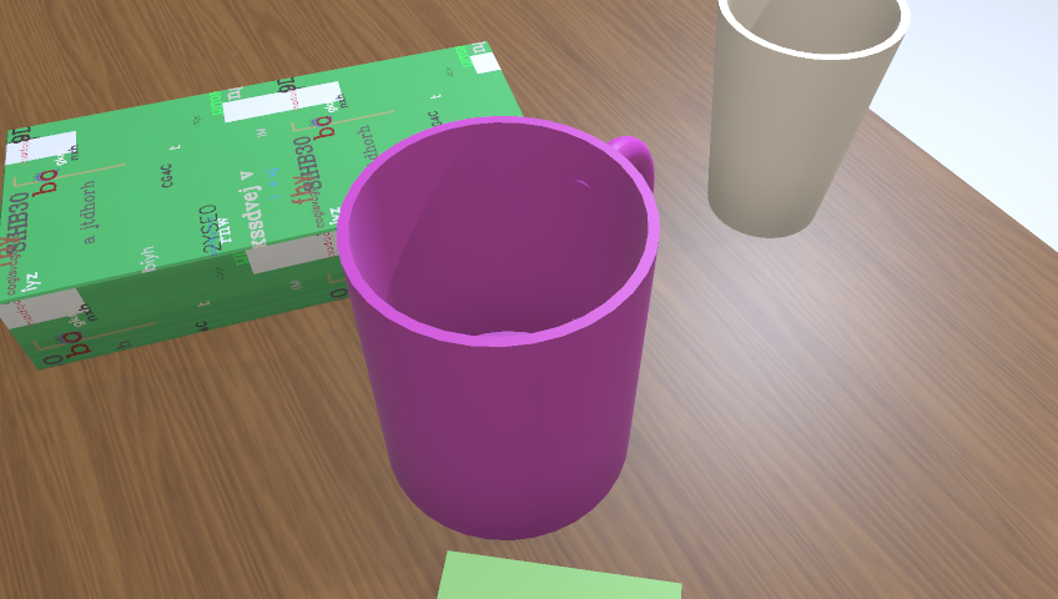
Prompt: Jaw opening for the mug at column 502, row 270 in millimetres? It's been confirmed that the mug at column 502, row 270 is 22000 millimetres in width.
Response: Roughly 78 millimetres. The 22000 millimetres figure must have the wrong number or unit.

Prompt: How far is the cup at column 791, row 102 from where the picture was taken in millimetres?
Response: 312 millimetres

